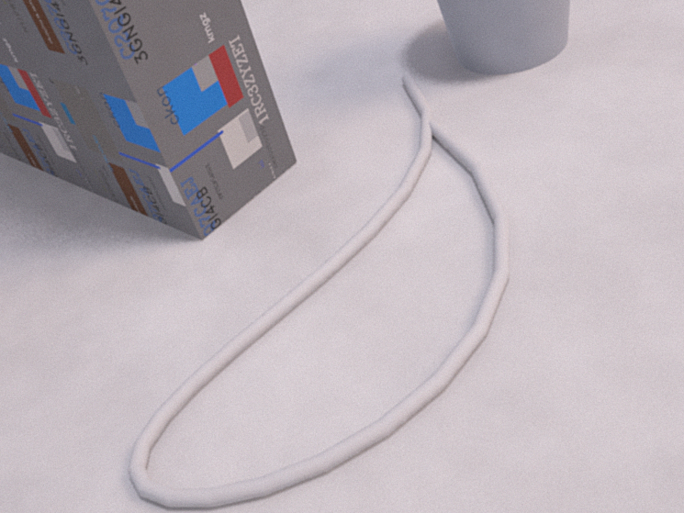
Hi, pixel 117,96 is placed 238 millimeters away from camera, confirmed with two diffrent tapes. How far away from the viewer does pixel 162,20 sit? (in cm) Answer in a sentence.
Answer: That's 23cm.
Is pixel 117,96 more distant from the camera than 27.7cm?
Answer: no
